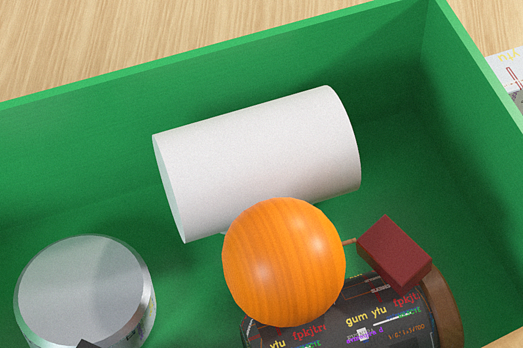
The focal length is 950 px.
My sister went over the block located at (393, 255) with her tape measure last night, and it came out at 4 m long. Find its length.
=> About 4 centimeters, going by the photo. Is 4 m a typo?
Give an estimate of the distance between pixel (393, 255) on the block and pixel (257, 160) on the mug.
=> 10 centimeters
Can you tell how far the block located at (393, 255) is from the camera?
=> 52 centimeters
